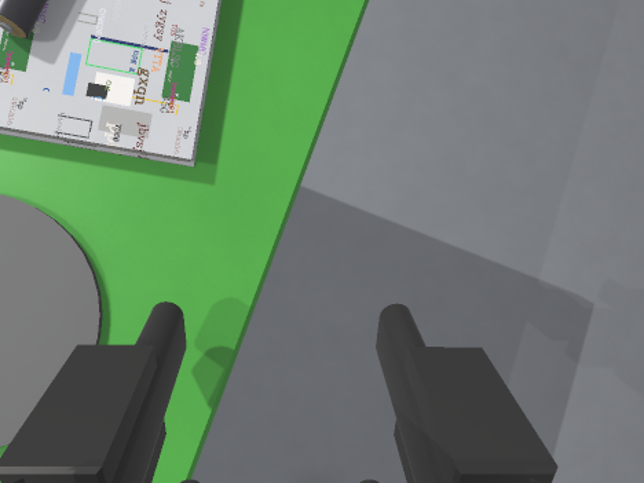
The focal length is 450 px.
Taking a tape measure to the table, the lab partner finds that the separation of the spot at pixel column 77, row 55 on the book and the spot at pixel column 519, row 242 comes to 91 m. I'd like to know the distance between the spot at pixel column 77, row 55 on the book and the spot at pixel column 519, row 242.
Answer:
91 m can't be right. It looks like about 91 cm.
